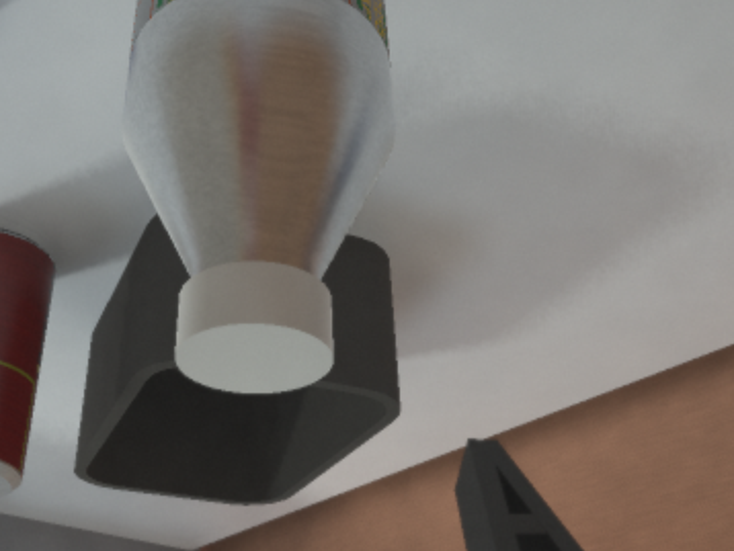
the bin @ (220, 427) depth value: 0.568 metres
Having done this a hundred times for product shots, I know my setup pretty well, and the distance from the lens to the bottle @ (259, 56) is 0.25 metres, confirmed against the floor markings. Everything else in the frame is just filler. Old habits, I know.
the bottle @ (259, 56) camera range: 0.25 metres
